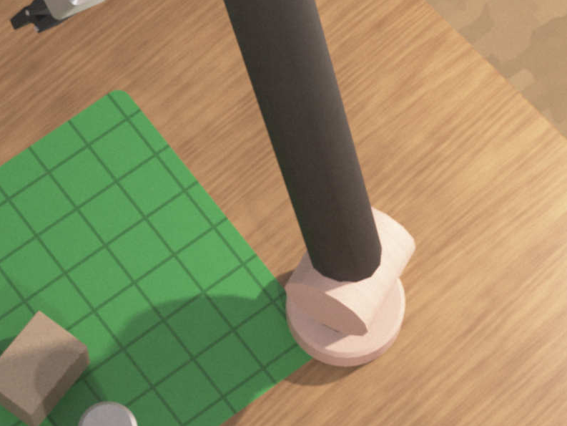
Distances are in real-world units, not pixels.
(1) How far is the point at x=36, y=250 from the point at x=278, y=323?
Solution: 0.25 meters
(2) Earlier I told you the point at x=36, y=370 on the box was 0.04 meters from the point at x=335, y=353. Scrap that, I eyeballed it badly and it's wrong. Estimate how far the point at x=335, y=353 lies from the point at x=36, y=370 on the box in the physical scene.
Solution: 0.28 meters
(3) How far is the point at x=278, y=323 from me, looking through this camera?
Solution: 2.32 meters
